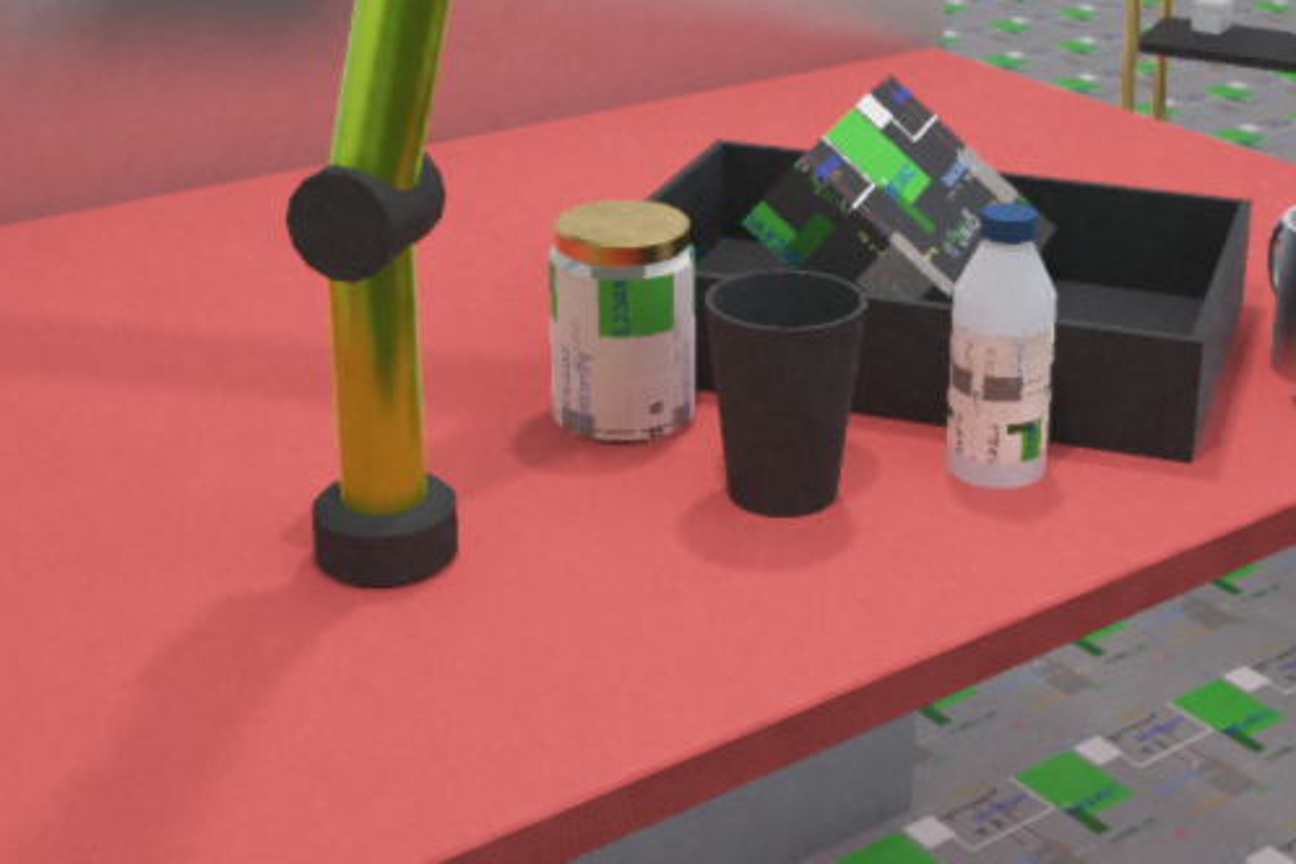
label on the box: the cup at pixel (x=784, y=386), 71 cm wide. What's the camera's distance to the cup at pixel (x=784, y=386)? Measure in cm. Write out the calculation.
71 cm can't be right, so I'll go by the picture.
True size ≈ 7.1 cm
Opposite edges: (716, 394), (852, 394)
Size in pixels = 852 - 716 = 136 px
Focal length ≈ 2080 px
Depth = focal length × true size / size in pixels = 2080 × 7.1 / 136 = 108.6 cm
